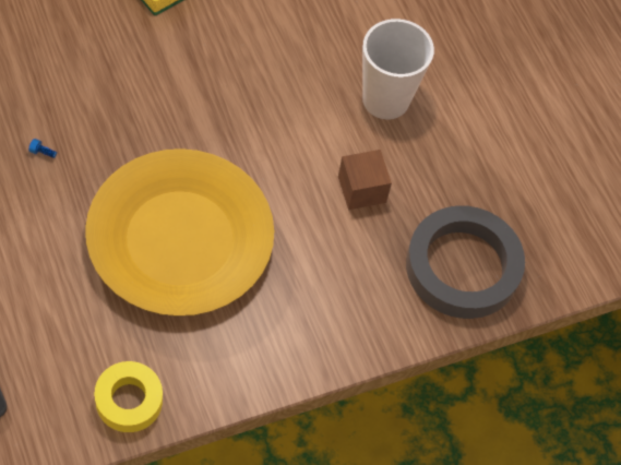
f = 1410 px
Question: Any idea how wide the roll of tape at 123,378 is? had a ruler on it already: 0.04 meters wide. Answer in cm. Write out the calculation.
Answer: Physical span ≈ 4.0 cm (as stated)
Answer: 4.0 cm
